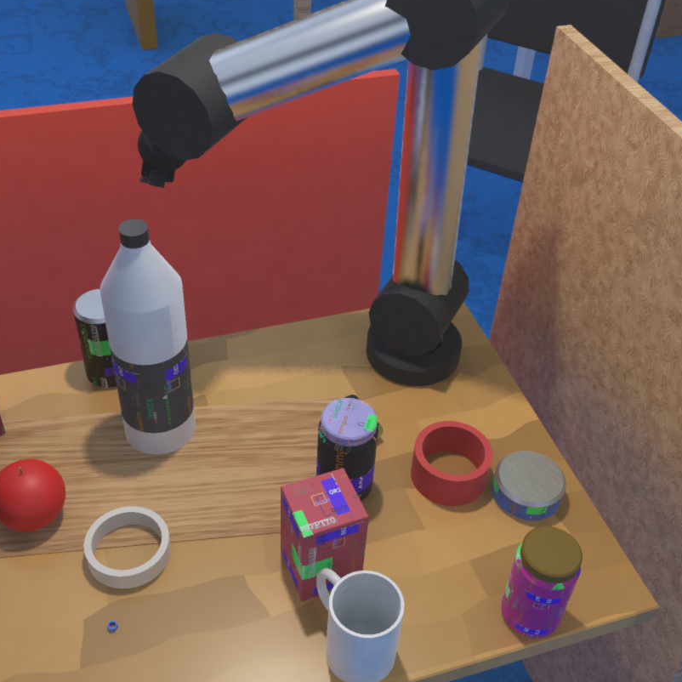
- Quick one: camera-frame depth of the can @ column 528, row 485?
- The distance between the lens and the can @ column 528, row 485 is 41.8 inches.
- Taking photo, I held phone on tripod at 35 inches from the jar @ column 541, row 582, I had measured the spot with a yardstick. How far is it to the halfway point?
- That comes to 17.5 inches.
